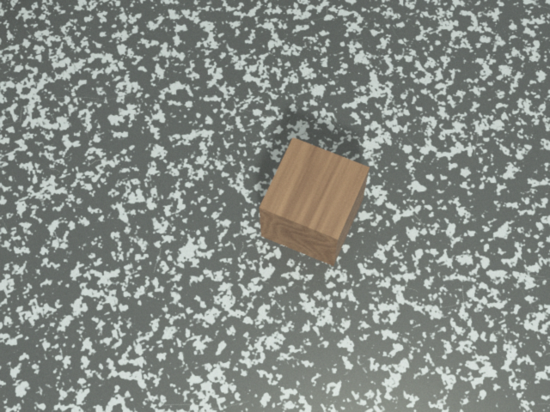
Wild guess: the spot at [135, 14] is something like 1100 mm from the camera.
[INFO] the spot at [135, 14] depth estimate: 613 mm
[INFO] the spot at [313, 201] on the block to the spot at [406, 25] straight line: 159 mm
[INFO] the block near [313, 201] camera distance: 515 mm
